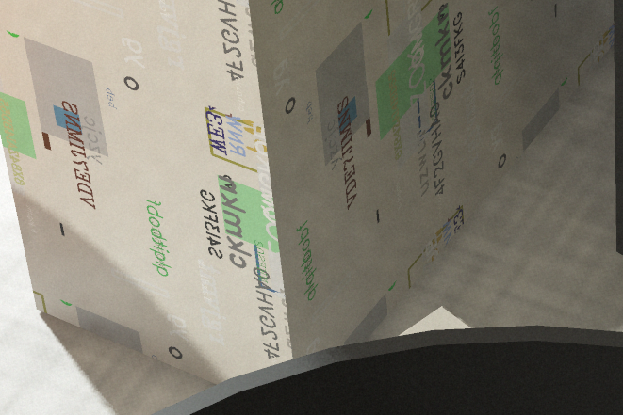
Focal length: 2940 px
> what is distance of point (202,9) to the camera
18.7 inches
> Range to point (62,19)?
19.6 inches
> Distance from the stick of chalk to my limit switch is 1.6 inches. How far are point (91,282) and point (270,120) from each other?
2.8 inches
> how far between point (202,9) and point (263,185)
1.4 inches
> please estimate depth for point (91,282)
21.4 inches
